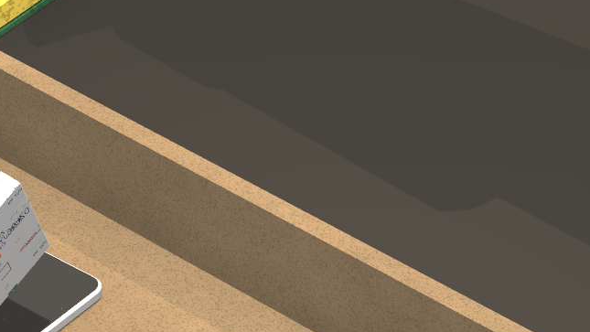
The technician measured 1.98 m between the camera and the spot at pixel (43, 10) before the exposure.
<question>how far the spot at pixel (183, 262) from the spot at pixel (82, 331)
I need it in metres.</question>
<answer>Straight line: 0.08 m.</answer>
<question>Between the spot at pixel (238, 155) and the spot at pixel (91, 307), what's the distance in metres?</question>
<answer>0.17 m</answer>
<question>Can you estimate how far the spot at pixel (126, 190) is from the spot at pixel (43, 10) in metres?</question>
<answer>0.25 m</answer>
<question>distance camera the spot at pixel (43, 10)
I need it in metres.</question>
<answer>You said it's 1.98 m.</answer>
